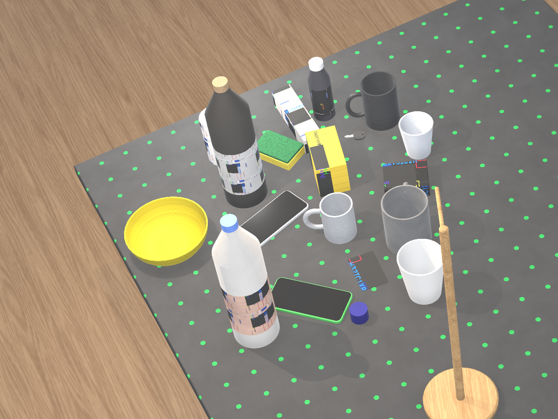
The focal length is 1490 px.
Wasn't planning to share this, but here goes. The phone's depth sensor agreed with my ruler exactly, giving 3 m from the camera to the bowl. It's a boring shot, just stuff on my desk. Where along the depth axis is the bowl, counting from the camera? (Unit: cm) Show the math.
Distance from the camera = 300.0 cm (your figure)
No estimate is needed, so the answer is 300.0 cm.
